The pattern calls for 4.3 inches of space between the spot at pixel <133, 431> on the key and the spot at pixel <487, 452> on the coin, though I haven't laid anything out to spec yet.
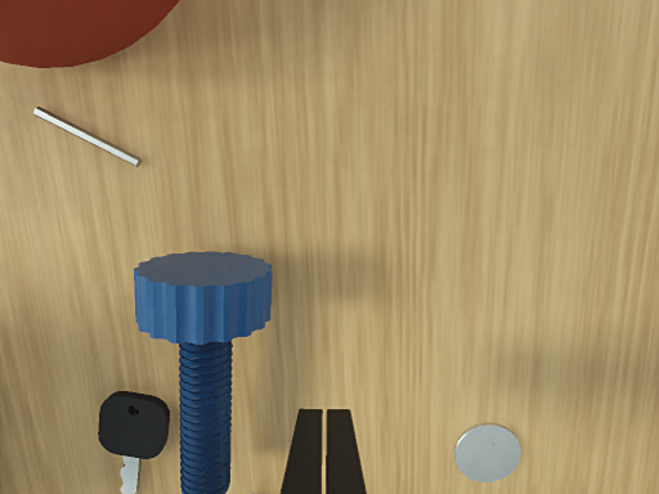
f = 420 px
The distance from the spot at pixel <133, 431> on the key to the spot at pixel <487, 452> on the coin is 5.1 inches.
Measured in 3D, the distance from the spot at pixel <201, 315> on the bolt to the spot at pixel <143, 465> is 3.7 inches.
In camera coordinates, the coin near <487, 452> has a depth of 6 inches.
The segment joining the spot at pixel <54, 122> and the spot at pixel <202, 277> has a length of 2.8 inches.
